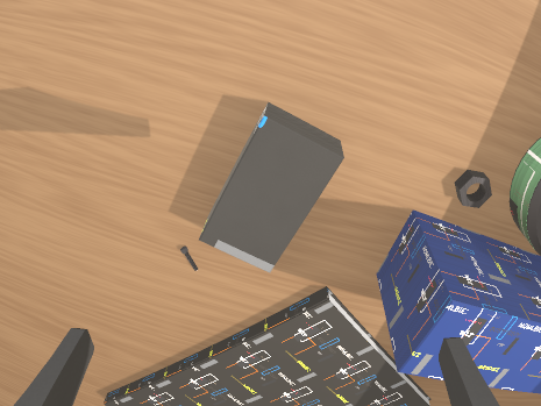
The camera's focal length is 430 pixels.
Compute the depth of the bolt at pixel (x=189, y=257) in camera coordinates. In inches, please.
About 10.7 in
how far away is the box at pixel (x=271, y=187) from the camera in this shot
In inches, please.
About 8.6 in
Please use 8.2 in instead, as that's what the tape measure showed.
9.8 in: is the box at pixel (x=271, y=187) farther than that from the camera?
No
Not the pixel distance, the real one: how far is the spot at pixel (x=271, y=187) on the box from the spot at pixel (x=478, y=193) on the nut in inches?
About 4.7 in
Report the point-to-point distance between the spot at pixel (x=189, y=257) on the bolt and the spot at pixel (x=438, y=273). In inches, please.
About 5.8 in
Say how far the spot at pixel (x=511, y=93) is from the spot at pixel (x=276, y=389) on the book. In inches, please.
About 10 in
